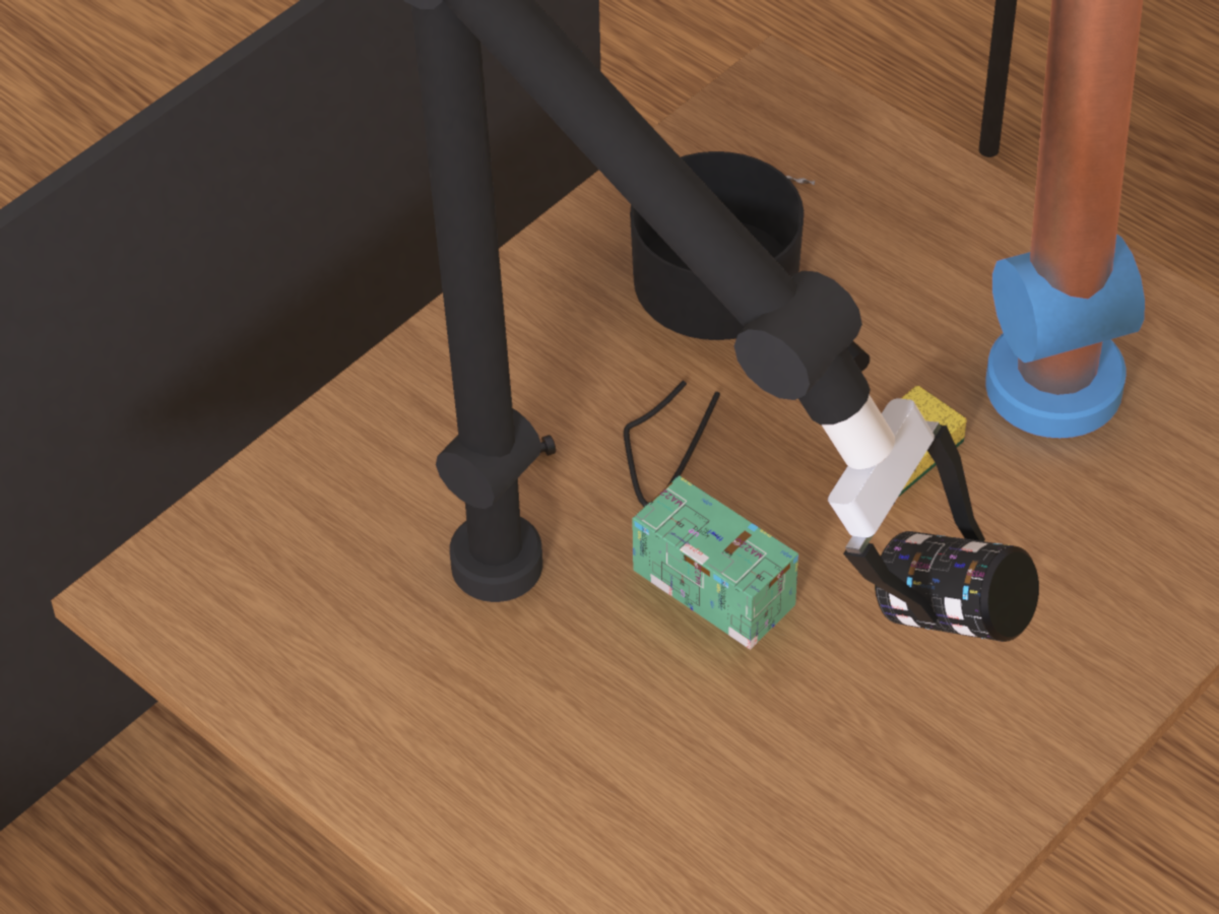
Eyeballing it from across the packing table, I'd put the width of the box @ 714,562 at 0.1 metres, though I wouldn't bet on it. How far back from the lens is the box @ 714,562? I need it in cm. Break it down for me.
Actual size ≈ 9.8 cm
Edge pixels: (685, 604), (743, 517)
Size in pixels = sqrt((743 - 685)^2 + (604 - 517)^2) = 105 px
Focal length ≈ 2930 px
Distance = focal length * actual size / size in pixels = 2930 * 9.8 / 105 = 273.5 cm
